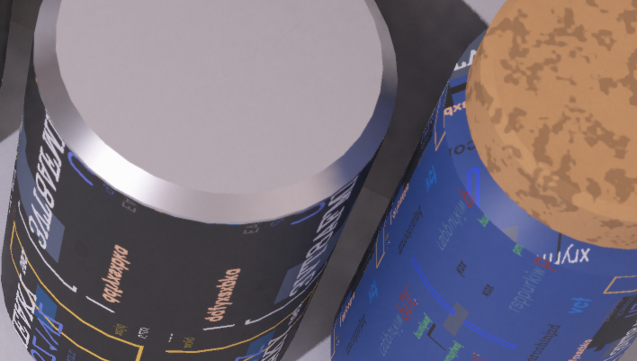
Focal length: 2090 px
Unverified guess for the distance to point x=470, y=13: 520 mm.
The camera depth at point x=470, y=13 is 460 mm.
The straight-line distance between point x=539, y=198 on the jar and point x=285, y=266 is 66 mm.
